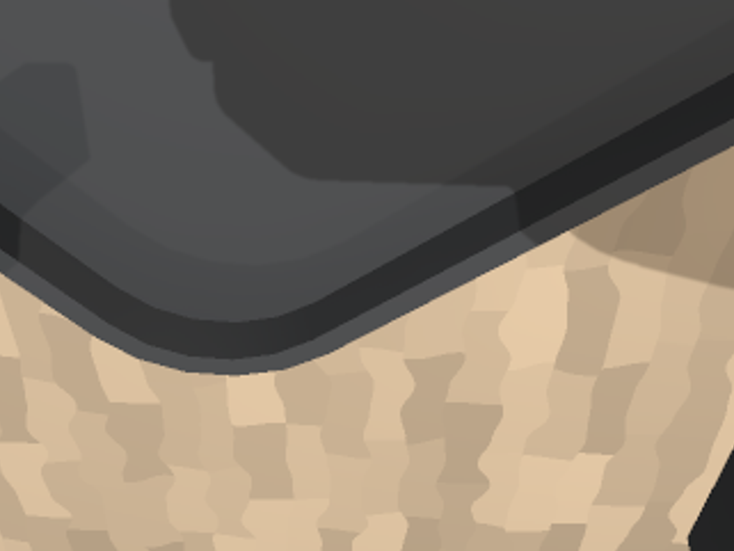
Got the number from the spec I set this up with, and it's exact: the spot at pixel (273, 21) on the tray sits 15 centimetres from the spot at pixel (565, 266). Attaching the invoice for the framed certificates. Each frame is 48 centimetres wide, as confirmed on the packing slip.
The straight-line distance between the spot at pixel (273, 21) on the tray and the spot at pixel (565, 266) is 15 centimetres.
